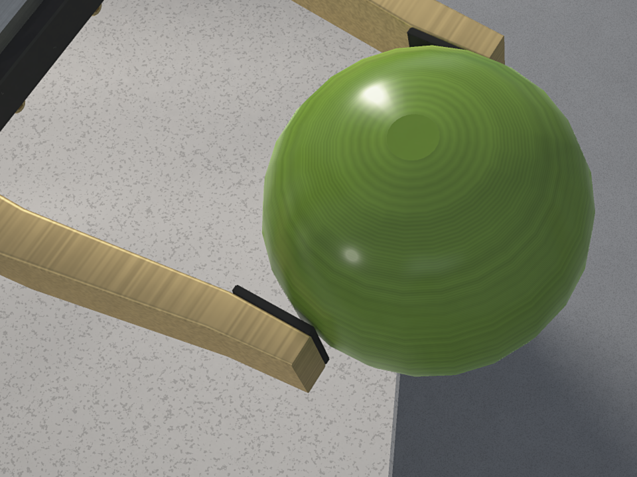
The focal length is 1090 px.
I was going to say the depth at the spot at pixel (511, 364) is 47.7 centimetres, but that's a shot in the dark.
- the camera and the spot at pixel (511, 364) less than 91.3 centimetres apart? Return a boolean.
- False
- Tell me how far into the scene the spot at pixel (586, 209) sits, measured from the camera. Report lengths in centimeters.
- 21.7 centimetres
